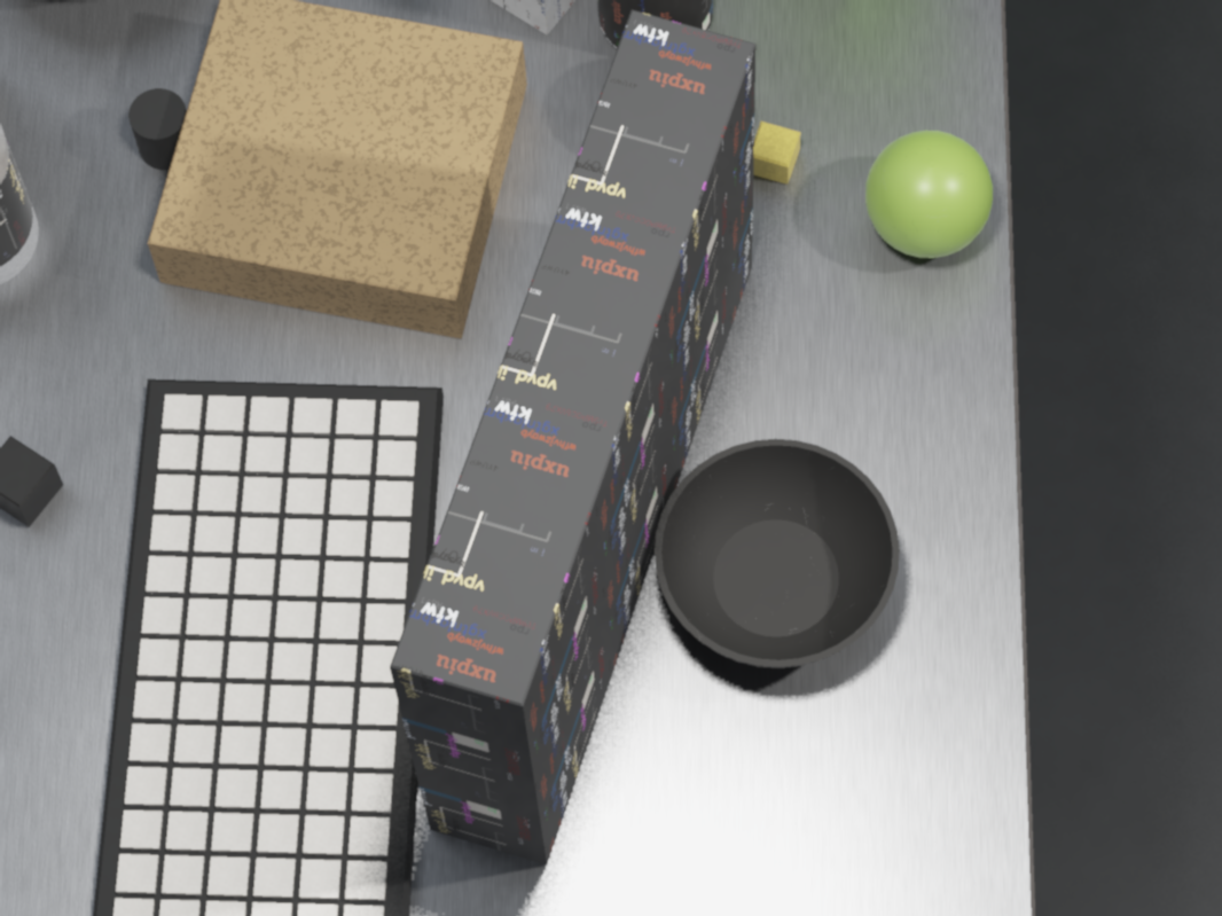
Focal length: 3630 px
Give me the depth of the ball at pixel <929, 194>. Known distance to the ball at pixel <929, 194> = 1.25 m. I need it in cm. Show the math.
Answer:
Distance ≈ 125.0 cm, as given
Answer: 125.0 cm
